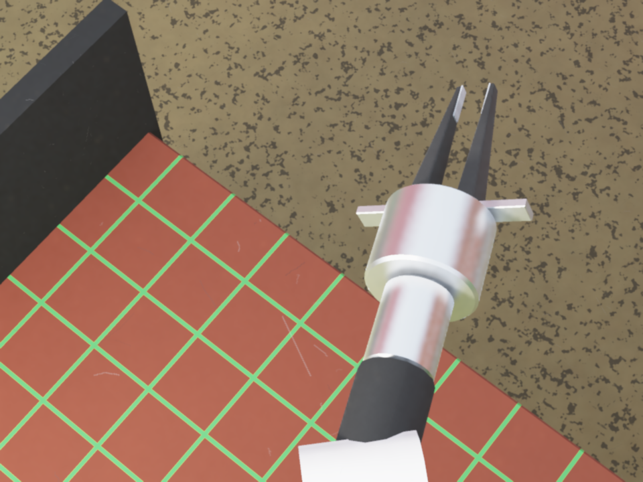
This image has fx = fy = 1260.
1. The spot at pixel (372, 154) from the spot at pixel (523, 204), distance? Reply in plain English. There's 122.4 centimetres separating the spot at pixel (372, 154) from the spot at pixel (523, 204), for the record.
The stated value is 122.4 centimetres.
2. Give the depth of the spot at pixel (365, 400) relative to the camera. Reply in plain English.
74.3 centimetres from the camera.
